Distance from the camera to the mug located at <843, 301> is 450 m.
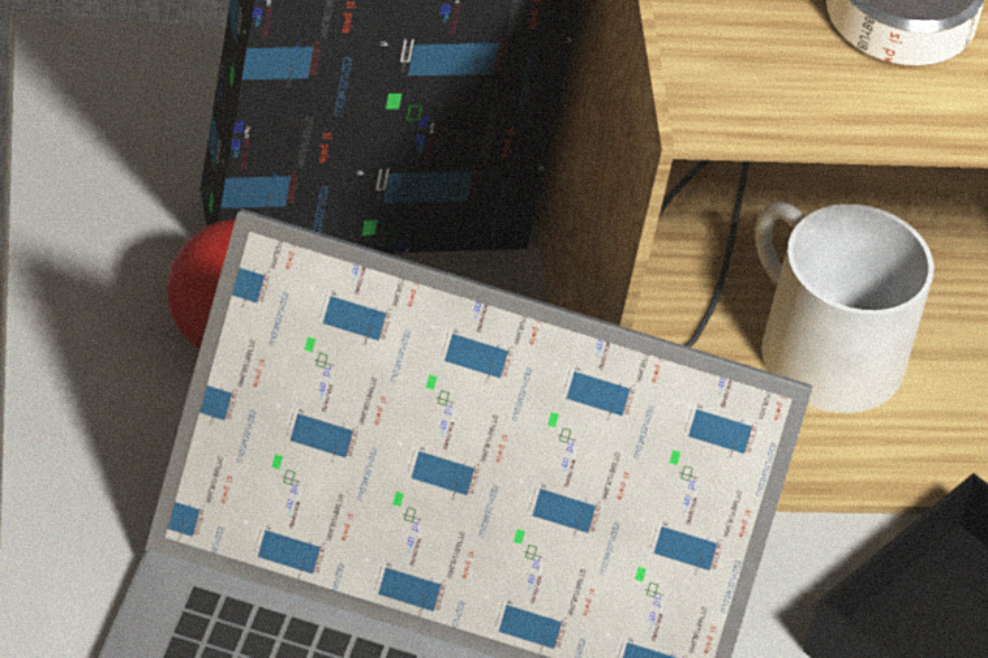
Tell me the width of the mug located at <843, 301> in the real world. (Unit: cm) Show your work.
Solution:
450 m can't be right, so I'll go by the picture.
Distance from the camera ≈ 342.3 cm
Opposite edges: (772, 306), (922, 311)
Apparent size = √((922 − 772)² + (311 − 306)²) = 150 px
Focal length ≈ 5900 px
True size = distance from the camera × apparent size / focal length = 342.3 × 150 / 5900 = 8.7 cm
